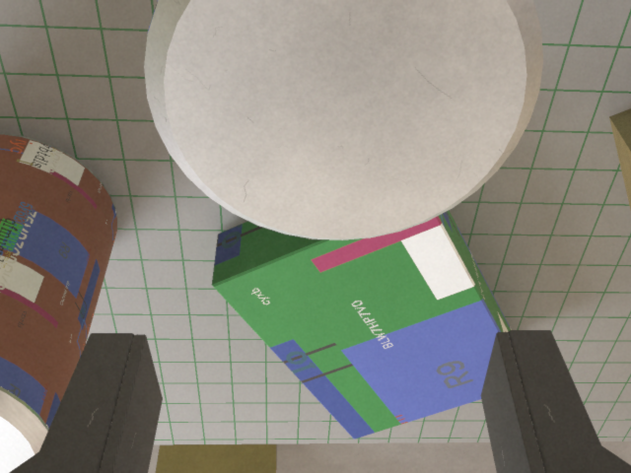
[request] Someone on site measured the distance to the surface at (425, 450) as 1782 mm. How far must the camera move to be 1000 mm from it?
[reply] 782 mm
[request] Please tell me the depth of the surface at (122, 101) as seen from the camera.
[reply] 262 mm
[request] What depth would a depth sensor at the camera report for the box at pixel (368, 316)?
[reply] 298 mm
